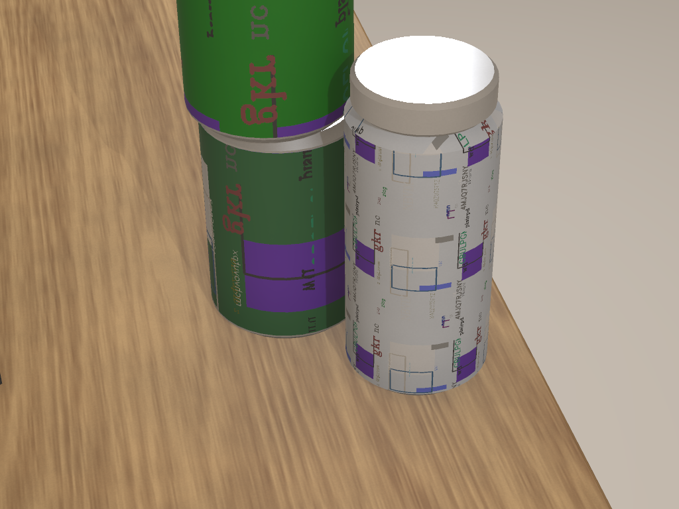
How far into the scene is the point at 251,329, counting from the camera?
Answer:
Approx. 67.3 centimeters.
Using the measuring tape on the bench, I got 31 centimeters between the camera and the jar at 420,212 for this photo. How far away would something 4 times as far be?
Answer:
124 centimeters.
